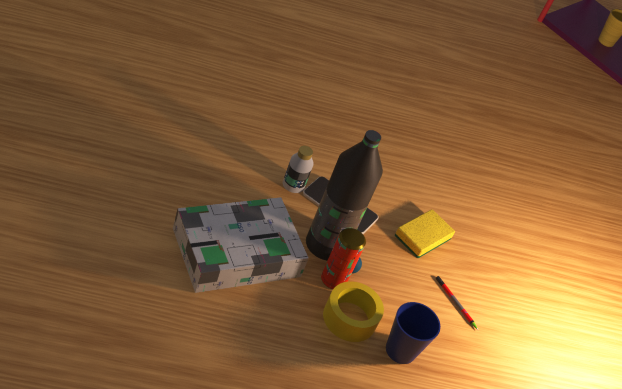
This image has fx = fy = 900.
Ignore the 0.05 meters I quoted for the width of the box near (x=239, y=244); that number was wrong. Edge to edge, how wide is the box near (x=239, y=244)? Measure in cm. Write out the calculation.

Depth ≈ 172.4 cm
Opposite edges: (180, 251), (297, 233)
Size in pixels = √((297 - 180)² + (251 - 233)²) = 118 px
True size = depth · size in pixels / focal length = 172.4 · 118 / 900 = 22.6 cm
